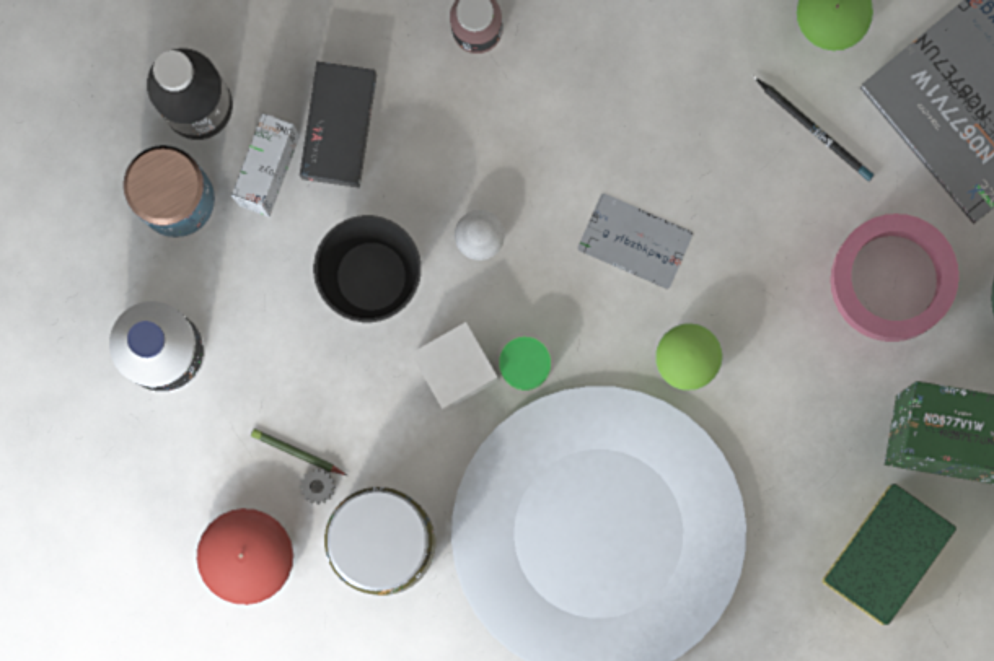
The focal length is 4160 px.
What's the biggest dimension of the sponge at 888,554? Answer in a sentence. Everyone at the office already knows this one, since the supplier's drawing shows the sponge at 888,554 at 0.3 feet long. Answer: The overall length of the sponge at 888,554 works out to 0.3 feet.
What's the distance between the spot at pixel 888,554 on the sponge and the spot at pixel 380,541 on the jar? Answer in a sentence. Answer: Measured in 3D, the distance from the spot at pixel 888,554 on the sponge to the spot at pixel 380,541 on the jar is 1.3 feet.
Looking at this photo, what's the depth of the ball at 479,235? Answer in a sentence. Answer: Seen from the camera, the ball at 479,235 lies at a depth of 10.4 feet.
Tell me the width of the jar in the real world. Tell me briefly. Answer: In reality, the jar is 0.3 feet wide.
